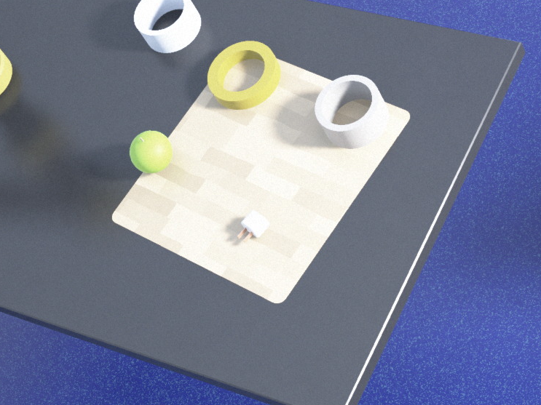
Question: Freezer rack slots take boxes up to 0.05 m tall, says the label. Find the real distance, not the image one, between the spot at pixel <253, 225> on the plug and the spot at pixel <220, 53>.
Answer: 0.32 m

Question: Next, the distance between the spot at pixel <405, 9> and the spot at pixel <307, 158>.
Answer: 1.18 m

